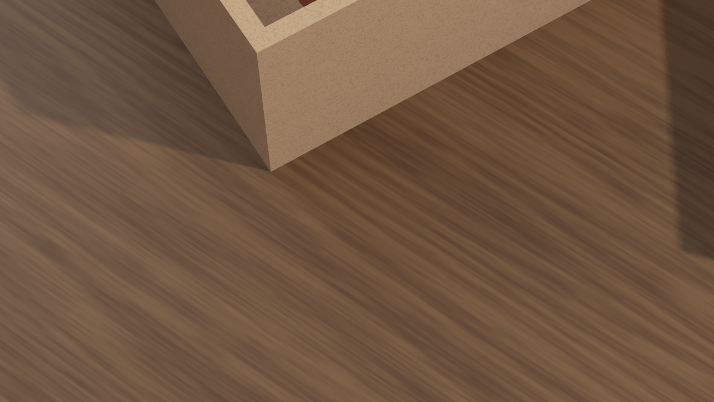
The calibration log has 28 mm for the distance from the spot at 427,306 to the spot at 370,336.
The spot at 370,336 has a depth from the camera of 854 mm.
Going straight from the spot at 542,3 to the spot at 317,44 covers 131 mm.
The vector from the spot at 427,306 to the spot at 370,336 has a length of 28 mm.
